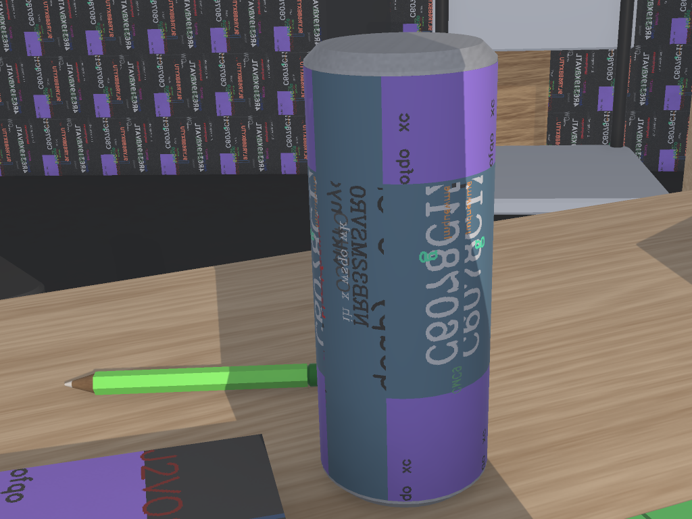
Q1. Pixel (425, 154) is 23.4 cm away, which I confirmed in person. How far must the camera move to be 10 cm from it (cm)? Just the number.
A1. 13.4

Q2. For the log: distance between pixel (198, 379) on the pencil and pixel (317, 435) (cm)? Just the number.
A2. 5.5

